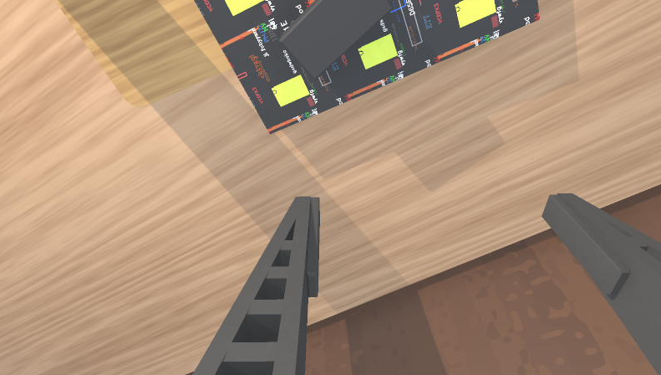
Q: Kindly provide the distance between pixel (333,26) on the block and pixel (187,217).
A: 10.4 in.
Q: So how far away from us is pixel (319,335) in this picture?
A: 20.1 in.
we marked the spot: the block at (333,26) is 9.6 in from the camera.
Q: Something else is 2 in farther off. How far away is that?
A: 11.6 in.
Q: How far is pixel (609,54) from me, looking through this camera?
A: 12.6 in.
